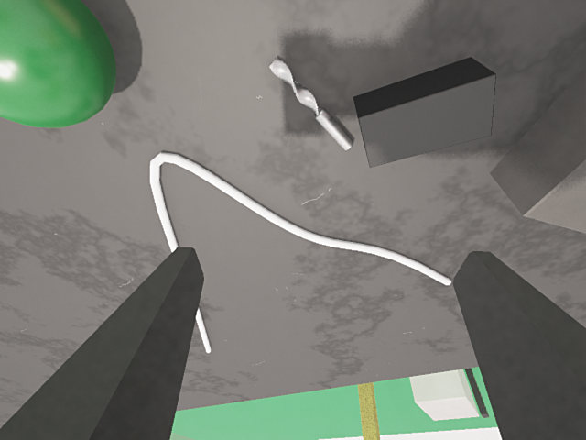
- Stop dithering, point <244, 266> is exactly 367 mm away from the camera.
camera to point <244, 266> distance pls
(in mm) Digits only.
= 367
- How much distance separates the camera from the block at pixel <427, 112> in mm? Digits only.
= 185
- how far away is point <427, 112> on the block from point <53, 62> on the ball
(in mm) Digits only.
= 212
